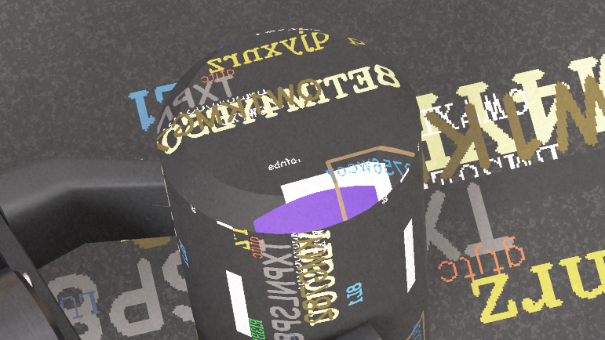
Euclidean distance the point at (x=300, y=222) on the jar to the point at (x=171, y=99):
48 mm.
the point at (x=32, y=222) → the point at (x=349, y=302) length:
90 mm.
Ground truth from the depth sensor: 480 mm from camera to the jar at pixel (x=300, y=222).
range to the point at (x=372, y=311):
516 mm.
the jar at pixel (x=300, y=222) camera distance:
480 mm.
